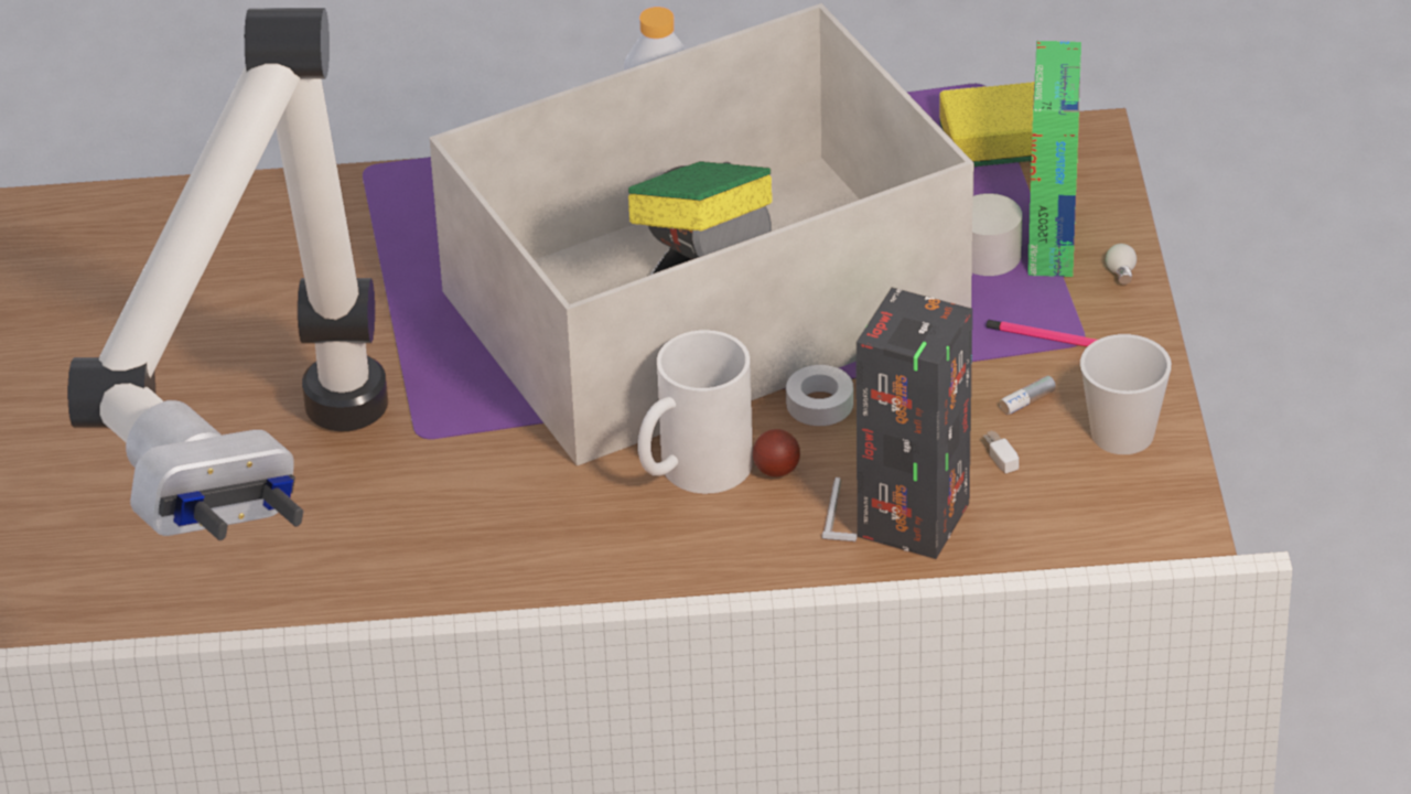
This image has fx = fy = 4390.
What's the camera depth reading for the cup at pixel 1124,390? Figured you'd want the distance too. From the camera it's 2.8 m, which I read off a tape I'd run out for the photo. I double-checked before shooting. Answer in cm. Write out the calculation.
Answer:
Depth = 280.0 cm (given)
There's nothing to calculate: the depth is 280.0 cm.
